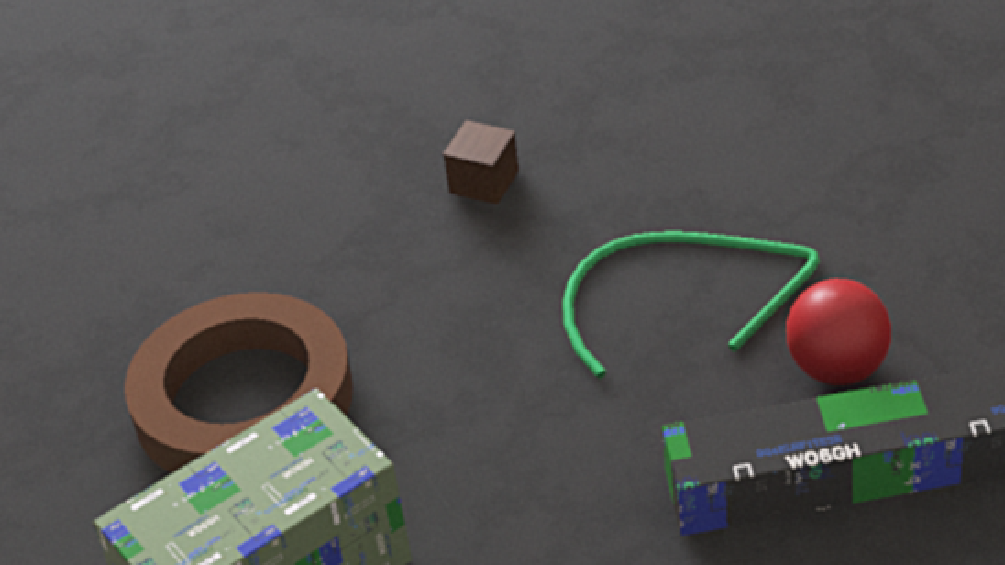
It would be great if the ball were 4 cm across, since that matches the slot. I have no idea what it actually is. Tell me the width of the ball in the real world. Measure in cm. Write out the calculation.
Depth: about 113.5 cm
Edges: (787, 332), (890, 332)
Size in pixels = 890 - 787 = 103 px
Focal length: about 2150 px
Real size = depth * size in pixels / focal length = 113.5 * 103 / 2150 = 5.4 cm
